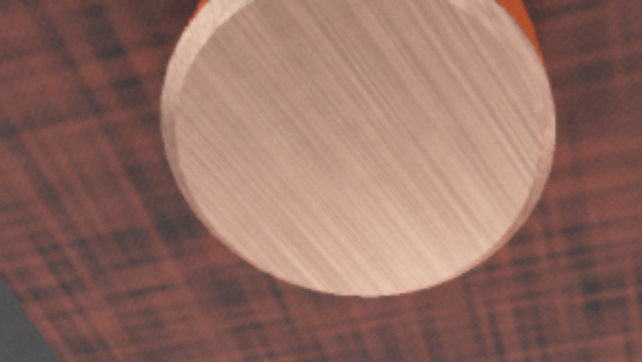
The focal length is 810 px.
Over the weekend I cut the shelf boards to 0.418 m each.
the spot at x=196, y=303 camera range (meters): 0.249
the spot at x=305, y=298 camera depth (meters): 0.244
